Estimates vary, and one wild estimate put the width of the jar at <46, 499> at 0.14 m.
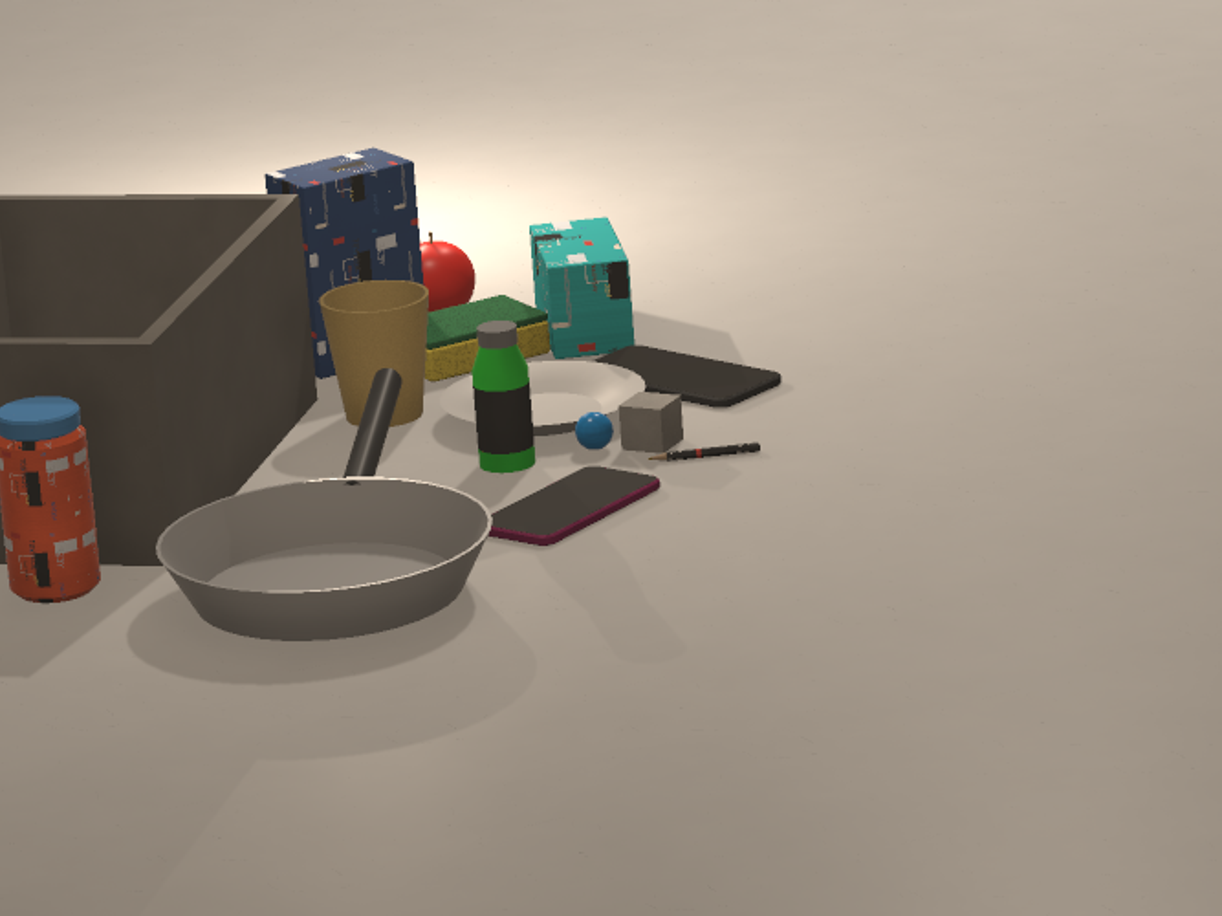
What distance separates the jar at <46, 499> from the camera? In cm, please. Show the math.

Physical size ≈ 6.5 cm
Opposite edges: (0, 504), (91, 494)
Apparent size = √((91 − 0)² + (504 − 494)²) = 92 px
Focal length ≈ 5400 px
Distance = focal length × physical size ÷ apparent size = 5400 × 6.5 ÷ 92 = 381.5 cm
